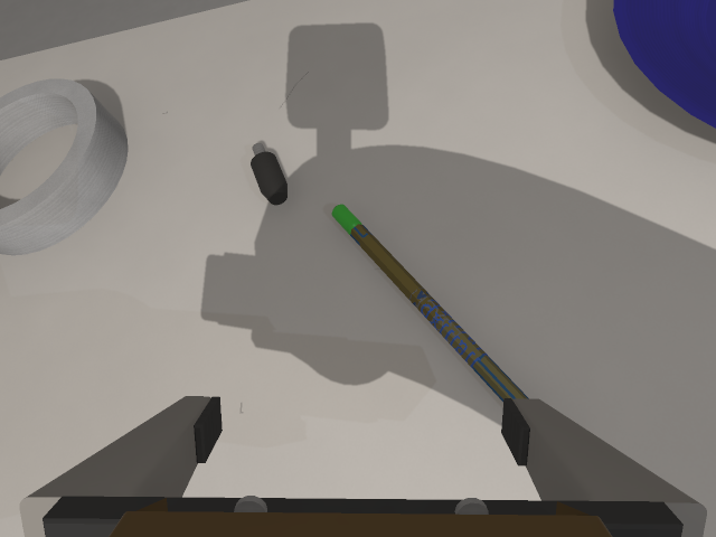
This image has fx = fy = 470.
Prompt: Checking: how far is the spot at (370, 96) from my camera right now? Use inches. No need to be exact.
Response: 9in

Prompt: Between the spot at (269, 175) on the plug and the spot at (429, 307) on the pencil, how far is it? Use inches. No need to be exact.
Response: 4in

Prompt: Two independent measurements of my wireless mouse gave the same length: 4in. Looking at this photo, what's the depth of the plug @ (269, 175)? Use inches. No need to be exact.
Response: 8in

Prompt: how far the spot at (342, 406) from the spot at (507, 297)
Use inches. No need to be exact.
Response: 3in

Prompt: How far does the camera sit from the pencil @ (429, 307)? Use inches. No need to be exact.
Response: 7in

